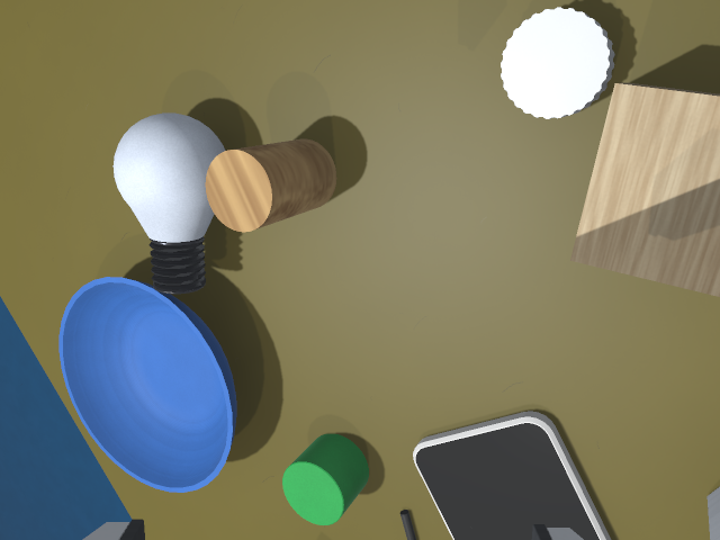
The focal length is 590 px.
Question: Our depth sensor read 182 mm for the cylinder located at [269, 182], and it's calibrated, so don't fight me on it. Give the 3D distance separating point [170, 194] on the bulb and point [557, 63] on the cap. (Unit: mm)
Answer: 132 millimeters

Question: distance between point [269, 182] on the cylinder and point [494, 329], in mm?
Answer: 91 millimeters

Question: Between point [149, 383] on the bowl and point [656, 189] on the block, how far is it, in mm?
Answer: 245 millimeters

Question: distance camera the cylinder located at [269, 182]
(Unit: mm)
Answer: 182 millimeters

